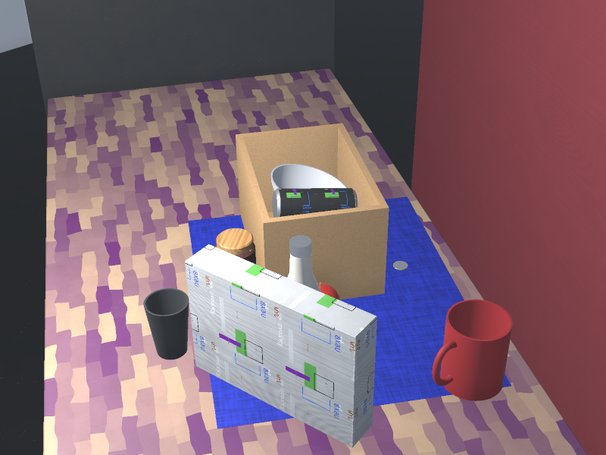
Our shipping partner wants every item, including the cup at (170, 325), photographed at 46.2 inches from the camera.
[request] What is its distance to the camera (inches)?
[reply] 50.3 inches
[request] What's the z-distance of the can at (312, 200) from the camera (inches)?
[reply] 55.4 inches
